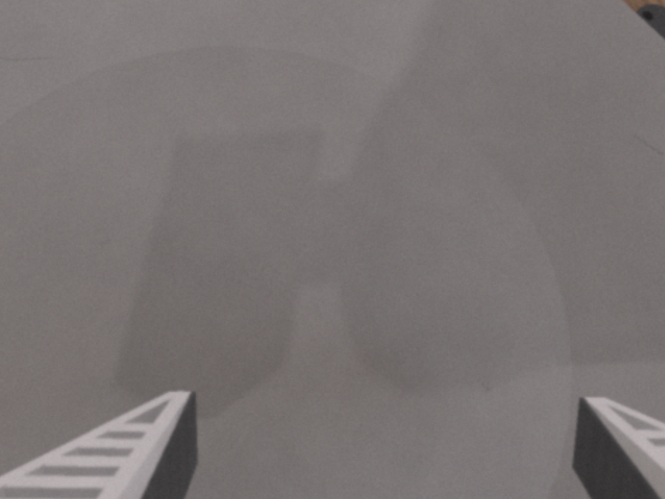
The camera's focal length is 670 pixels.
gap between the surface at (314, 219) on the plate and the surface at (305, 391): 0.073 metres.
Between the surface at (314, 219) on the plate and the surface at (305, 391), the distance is 0.073 metres.
